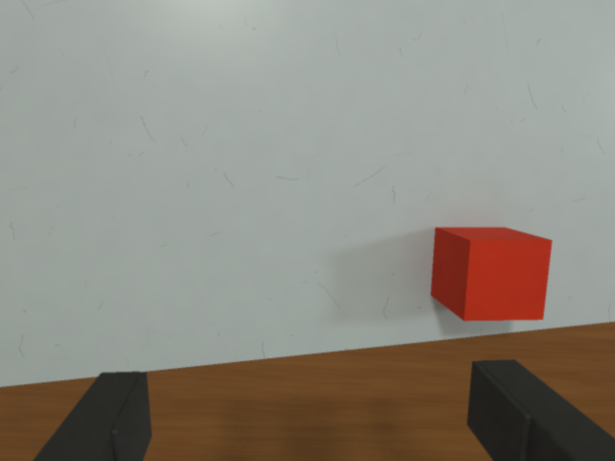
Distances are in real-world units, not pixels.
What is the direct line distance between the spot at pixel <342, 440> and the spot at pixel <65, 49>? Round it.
approximately 29 centimeters
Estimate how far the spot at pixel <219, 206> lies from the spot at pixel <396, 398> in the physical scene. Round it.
approximately 17 centimeters
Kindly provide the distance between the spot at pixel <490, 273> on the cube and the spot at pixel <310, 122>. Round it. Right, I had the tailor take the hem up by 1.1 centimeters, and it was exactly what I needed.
approximately 13 centimeters
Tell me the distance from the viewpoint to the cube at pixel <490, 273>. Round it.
approximately 23 centimeters
